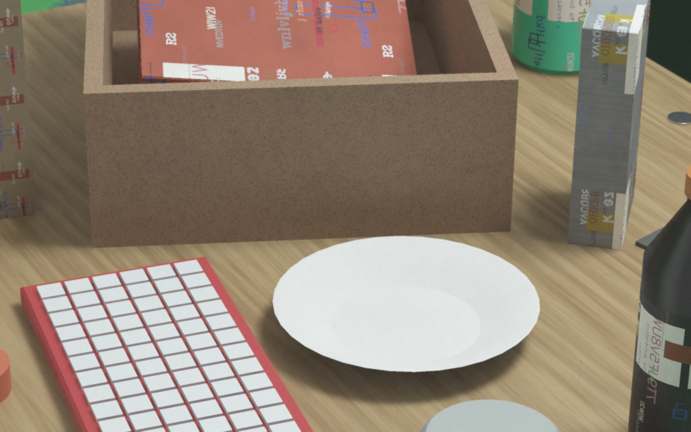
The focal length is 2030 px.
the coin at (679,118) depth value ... 163.2 centimeters.
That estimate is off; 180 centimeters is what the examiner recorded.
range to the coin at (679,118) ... 180 centimeters.
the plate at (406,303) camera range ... 150.7 centimeters.
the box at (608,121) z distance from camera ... 154.2 centimeters.
